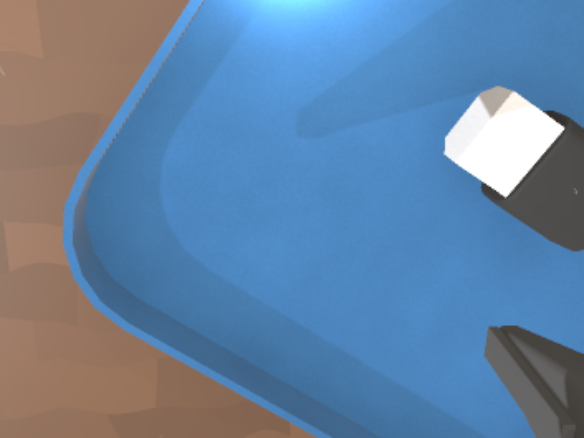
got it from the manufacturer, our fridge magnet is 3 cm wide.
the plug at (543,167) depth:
14 cm.
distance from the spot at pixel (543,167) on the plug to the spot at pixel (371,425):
10 cm.
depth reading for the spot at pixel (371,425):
19 cm.
